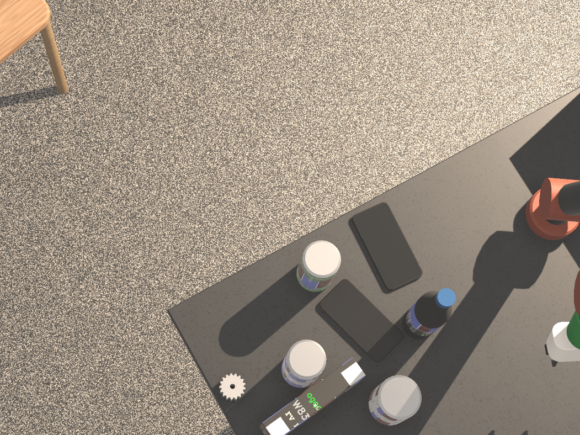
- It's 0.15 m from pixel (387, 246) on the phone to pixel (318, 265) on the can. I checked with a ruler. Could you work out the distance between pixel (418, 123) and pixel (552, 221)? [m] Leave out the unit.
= 0.87
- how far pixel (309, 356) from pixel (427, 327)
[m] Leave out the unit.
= 0.16
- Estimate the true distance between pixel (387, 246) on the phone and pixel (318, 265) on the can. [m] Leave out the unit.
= 0.15
